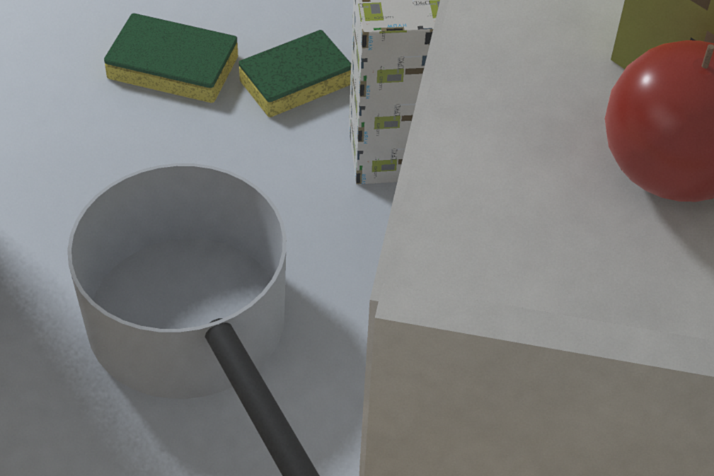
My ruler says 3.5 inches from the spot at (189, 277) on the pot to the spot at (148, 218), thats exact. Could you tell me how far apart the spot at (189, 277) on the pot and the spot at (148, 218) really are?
3.5 inches.
